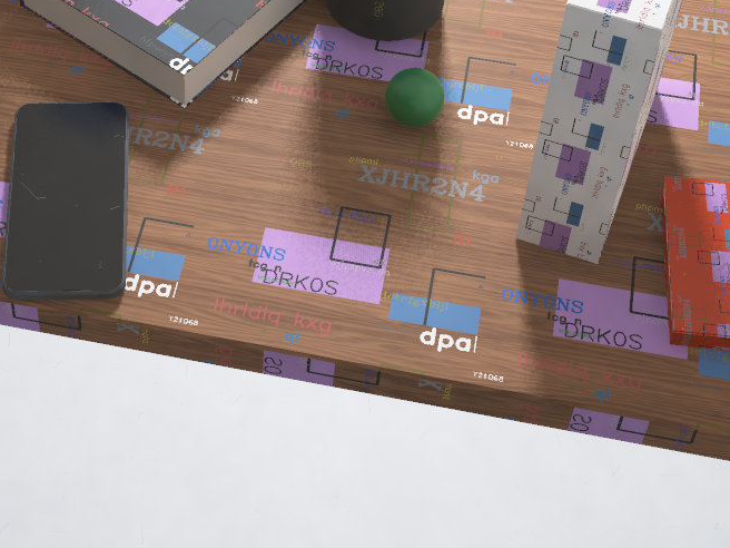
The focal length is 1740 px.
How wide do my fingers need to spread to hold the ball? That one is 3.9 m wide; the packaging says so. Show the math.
3.9 m can't be right, so I'll go by the picture.
Depth ≈ 115.3 cm
Opposite edges: (385, 97), (444, 97)
Apparent span = 444 − 385 = 59 px
Actual span = depth × apparent span ÷ focal length = 115.3 × 59 ÷ 1740 = 3.9 cm
